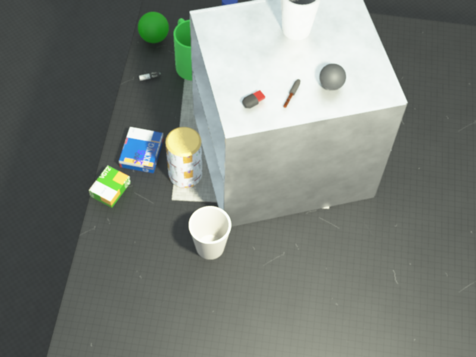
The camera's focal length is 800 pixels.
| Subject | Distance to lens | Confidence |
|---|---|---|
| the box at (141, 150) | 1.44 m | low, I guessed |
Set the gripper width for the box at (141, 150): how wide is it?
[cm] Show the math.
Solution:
Depth: about 159.2 cm
Endpoints: (124, 144), (158, 155)
Apparent size = sqrt((158 - 124)^2 + (155 - 144)^2) = 36 px
Real size = depth * apparent size / focal length = 159.2 * 36 / 800 = 7.2 cm
